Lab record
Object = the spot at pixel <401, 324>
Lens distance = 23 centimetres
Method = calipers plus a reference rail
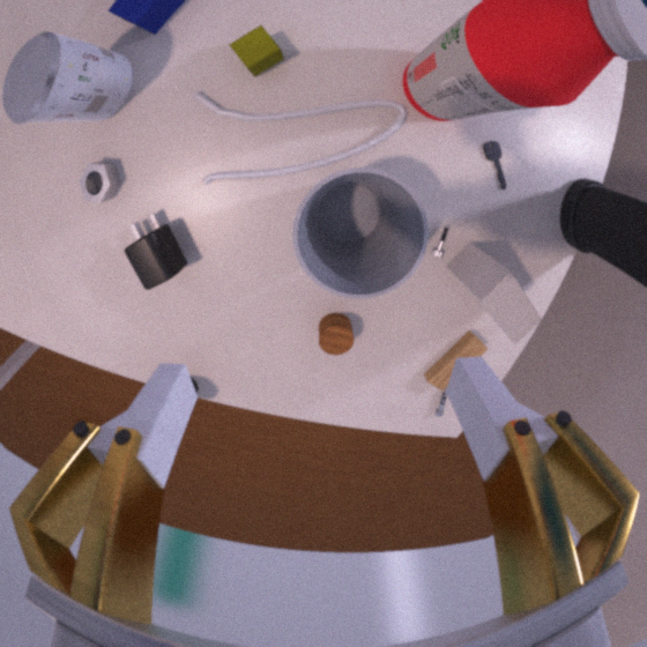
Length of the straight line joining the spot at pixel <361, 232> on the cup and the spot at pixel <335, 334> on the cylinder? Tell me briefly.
Straight line: 7.3 centimetres.
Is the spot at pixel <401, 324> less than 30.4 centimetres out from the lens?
yes
